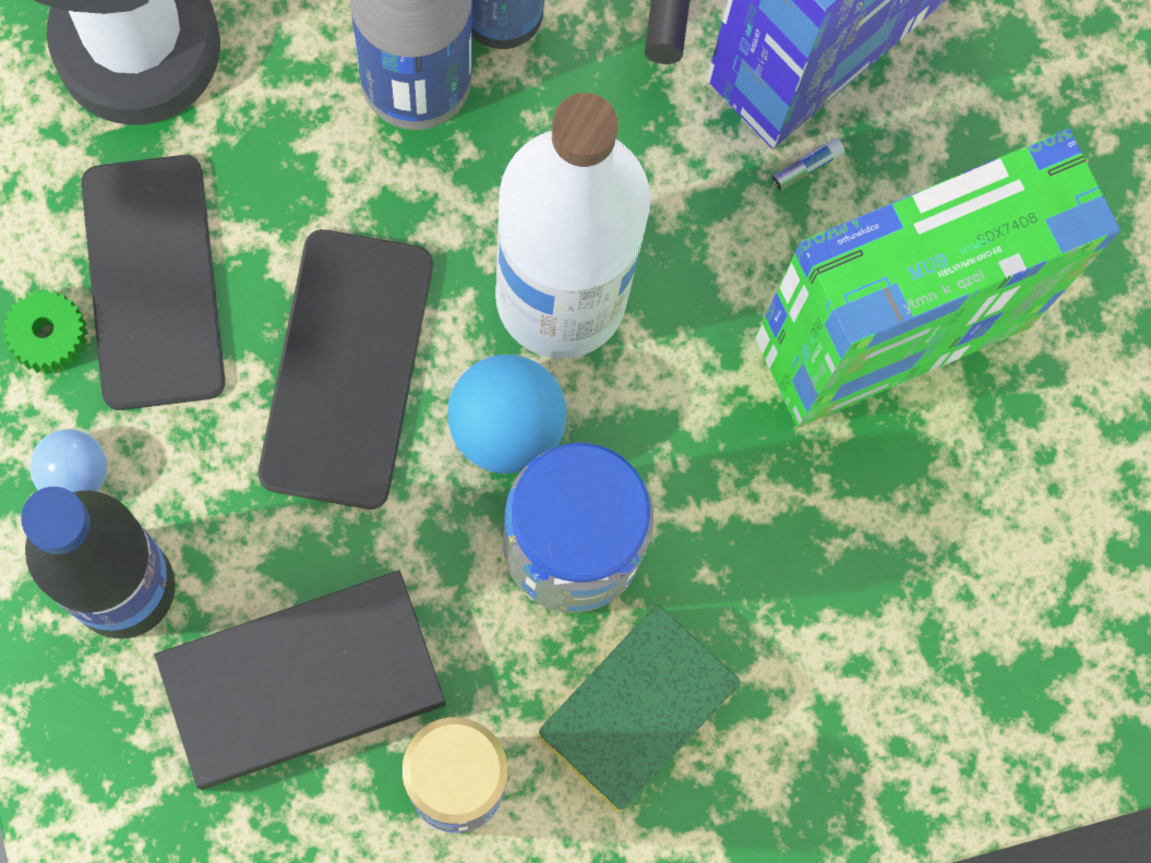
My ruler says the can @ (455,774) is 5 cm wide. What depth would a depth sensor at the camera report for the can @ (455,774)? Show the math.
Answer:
Physical span ≈ 5.0 cm (given)
Opposite edges: (403, 775), (506, 775)
Apparent span = 506 - 403 = 103 px
Focal length ≈ 2410 px
Depth = focal length × physical span / apparent span = 2410 × 5.0 / 103 = 117.0 cm
